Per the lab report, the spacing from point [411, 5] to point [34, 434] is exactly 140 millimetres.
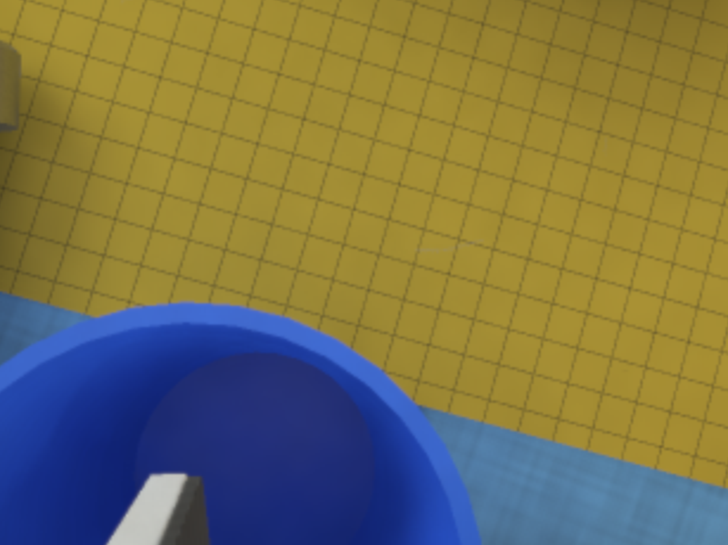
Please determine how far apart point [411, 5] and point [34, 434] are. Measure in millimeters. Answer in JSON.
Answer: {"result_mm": 140}
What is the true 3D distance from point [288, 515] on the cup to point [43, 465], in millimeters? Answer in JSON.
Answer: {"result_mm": 73}
